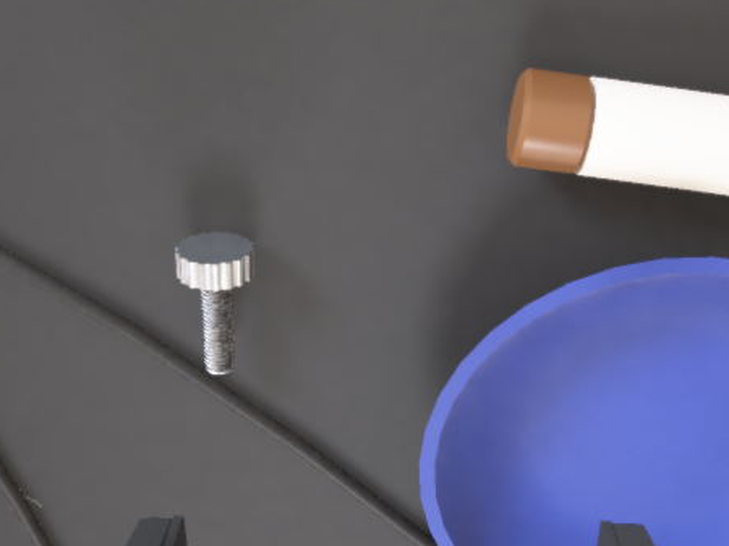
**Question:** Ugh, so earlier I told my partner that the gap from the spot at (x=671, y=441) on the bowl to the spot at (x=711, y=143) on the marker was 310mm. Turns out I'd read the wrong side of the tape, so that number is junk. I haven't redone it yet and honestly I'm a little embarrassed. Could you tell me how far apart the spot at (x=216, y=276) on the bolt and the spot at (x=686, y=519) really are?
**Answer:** 116mm

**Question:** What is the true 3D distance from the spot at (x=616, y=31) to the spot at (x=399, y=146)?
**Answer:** 43mm

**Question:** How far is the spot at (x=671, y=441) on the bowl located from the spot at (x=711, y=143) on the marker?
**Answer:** 71mm

